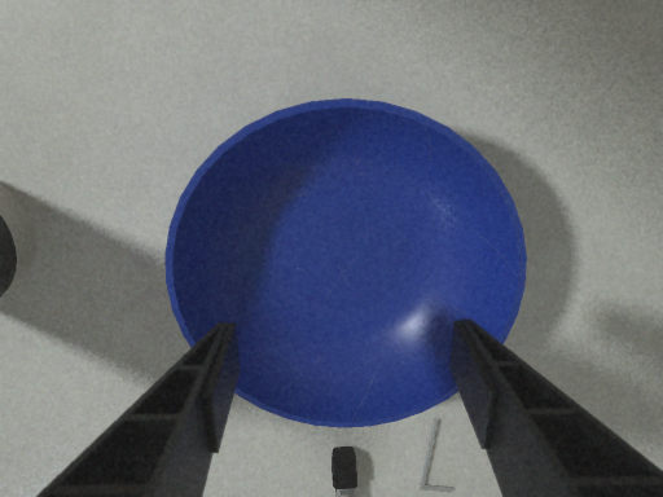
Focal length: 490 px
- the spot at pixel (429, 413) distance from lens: 269 millimeters.
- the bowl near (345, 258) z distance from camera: 232 millimeters.
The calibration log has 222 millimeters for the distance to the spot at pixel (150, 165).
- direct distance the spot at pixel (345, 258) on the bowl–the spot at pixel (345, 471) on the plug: 124 millimeters.
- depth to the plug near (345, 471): 270 millimeters.
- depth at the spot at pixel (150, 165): 222 millimeters.
